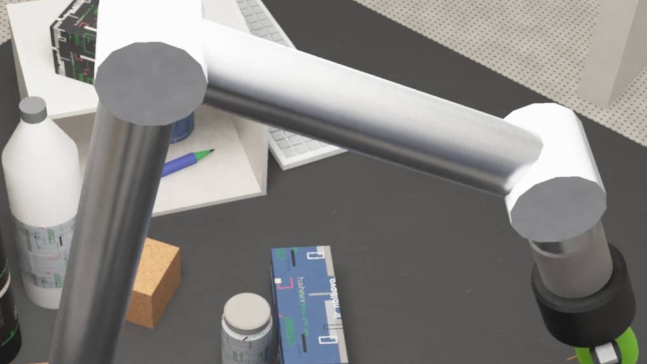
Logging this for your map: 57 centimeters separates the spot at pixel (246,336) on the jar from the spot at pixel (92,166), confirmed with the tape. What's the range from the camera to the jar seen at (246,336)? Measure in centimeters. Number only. 147.3
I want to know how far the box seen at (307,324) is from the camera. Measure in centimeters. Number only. 151.3
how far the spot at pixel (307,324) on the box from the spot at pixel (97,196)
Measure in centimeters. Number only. 60.1
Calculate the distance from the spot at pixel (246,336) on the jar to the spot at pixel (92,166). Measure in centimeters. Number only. 57
